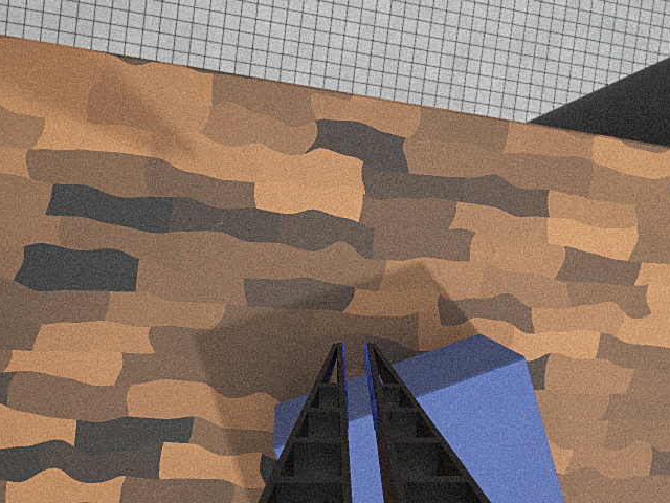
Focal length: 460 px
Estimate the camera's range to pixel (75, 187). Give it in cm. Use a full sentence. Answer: The camera is separated from pixel (75, 187) by 23.9cm.
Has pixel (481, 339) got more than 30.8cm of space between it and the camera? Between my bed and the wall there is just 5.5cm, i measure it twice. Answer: No.
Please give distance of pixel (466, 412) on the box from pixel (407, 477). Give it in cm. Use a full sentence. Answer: The 3D distance between pixel (466, 412) on the box and pixel (407, 477) comes to 12.9cm.
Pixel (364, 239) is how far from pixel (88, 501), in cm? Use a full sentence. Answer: Between pixel (88, 501) and pixel (364, 239), the distance is 20.3cm.
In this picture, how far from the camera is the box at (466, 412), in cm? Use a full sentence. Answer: Measured from the camera, the box at (466, 412) is 21.3cm away.
